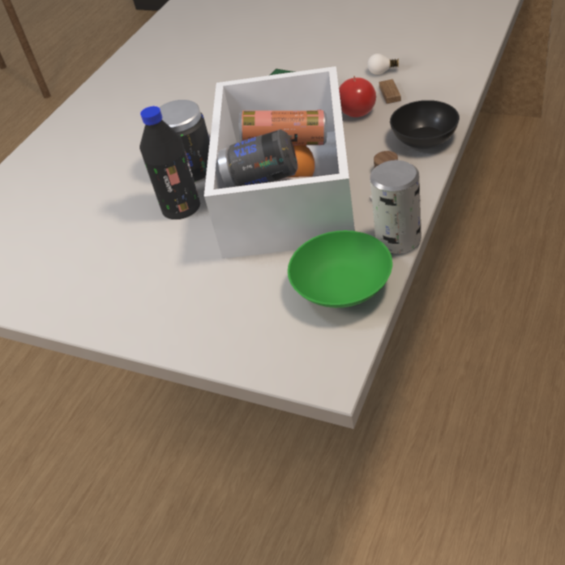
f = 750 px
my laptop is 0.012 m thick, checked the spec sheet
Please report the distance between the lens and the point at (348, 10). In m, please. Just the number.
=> 1.614
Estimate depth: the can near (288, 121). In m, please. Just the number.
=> 1.133
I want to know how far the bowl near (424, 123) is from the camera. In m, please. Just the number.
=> 1.267
